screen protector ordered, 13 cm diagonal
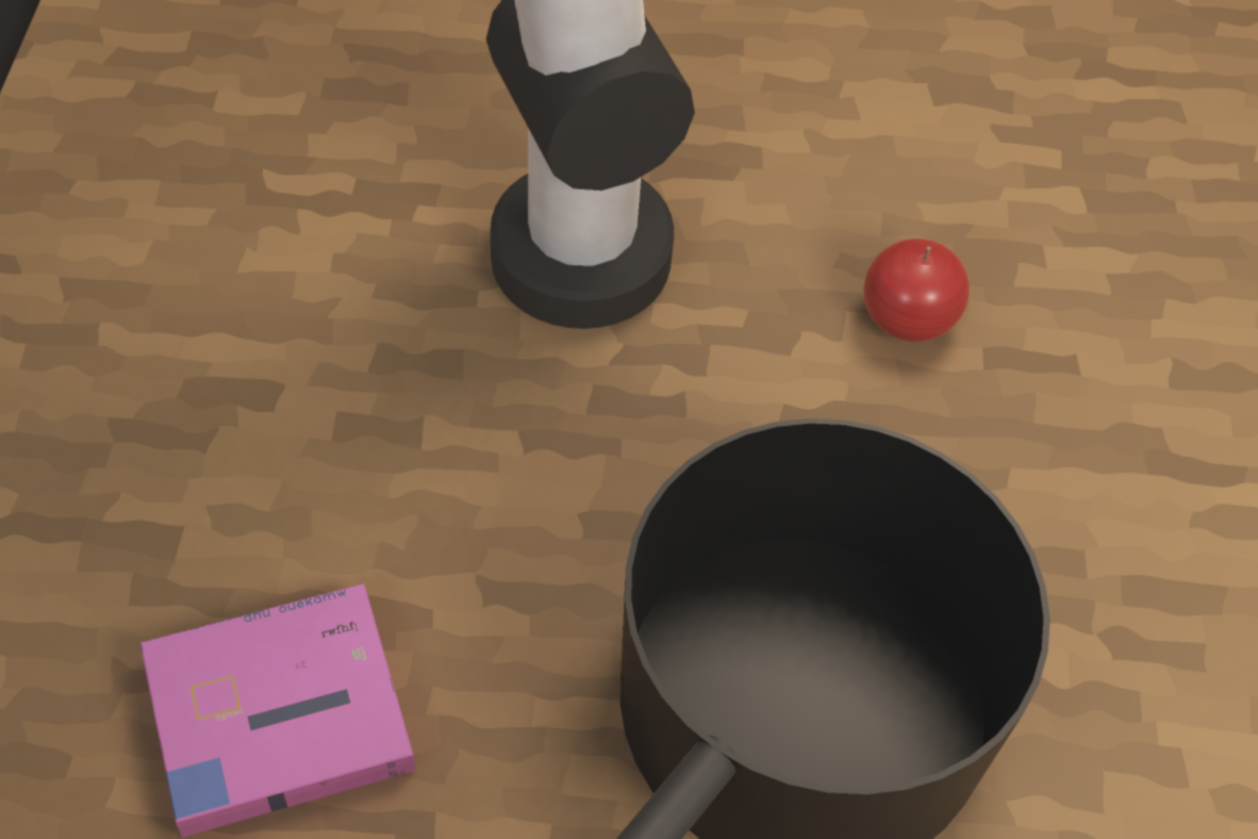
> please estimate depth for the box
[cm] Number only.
87.2
